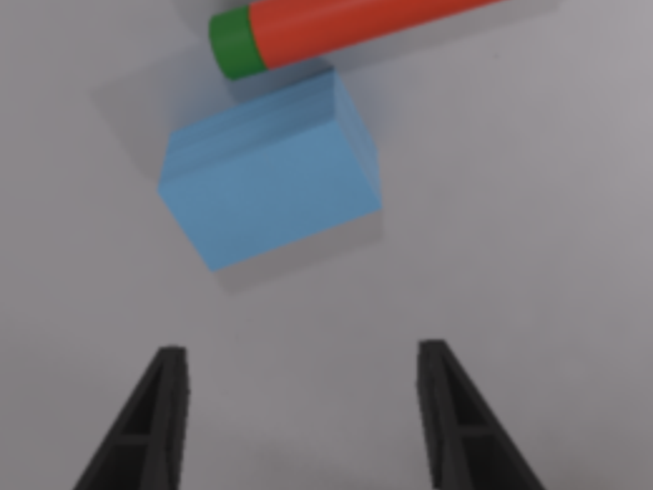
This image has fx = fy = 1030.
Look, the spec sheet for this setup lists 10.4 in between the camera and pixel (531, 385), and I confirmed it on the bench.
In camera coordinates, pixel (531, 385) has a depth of 10.4 in.
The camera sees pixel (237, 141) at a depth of 7.9 in.
